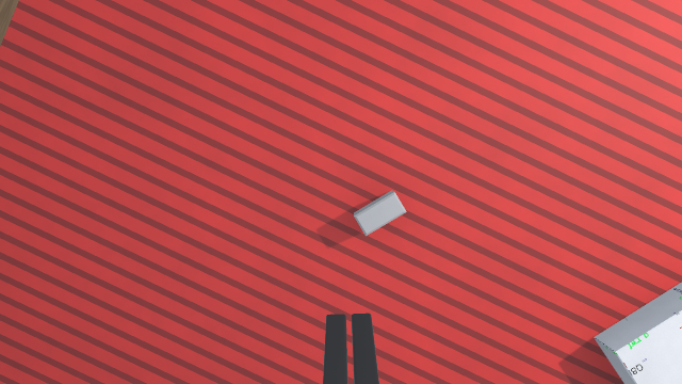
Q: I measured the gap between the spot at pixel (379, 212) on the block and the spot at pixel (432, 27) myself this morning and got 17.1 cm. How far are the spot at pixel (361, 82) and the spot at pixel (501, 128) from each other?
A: about 13.2 cm
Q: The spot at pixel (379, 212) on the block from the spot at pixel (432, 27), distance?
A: 17.1 cm
